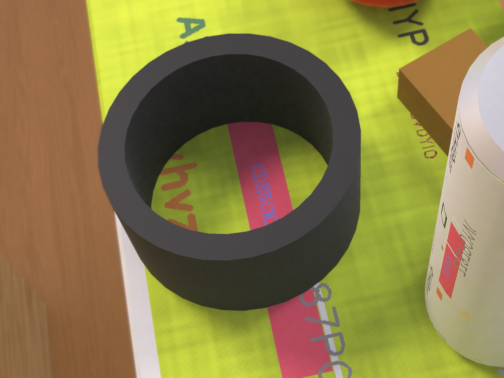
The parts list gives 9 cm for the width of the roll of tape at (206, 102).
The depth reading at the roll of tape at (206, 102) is 35 cm.
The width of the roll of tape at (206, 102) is 9 cm.
